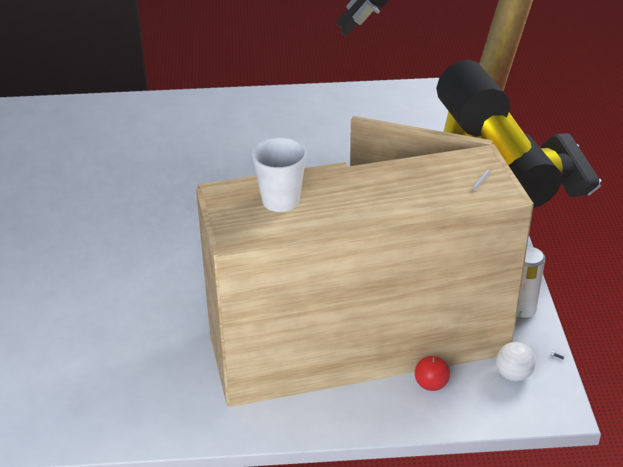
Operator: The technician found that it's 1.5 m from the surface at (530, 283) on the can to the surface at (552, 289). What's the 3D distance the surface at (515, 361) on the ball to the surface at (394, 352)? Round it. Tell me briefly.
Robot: It comes to 0.2 m.
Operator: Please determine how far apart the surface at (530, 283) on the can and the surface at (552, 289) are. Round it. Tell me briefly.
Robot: That's given as 1.5 m.
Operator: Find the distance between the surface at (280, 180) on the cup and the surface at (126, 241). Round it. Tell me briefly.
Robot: I get 0.6 m.
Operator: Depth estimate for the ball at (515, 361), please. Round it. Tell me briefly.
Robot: It's 1.7 m away.
